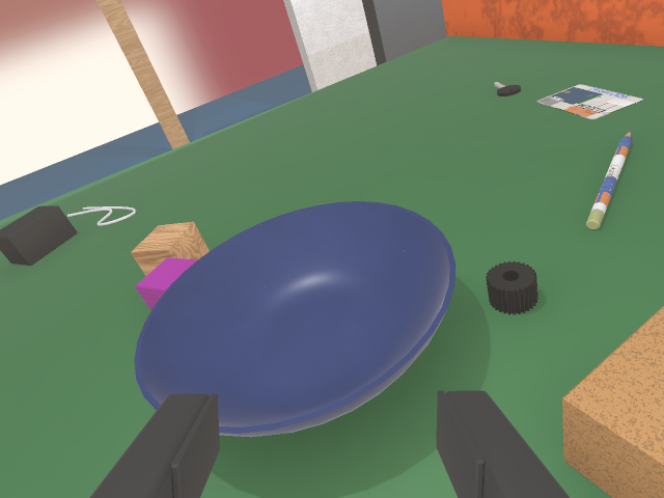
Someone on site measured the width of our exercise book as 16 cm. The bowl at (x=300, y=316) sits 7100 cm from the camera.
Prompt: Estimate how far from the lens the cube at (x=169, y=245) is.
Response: 36.8 cm

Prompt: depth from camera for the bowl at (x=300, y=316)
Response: I think there's been a mix-up: it looks like 30.3 cm, not 7100 cm.

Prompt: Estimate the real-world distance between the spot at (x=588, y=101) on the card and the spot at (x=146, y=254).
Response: 44.7 cm

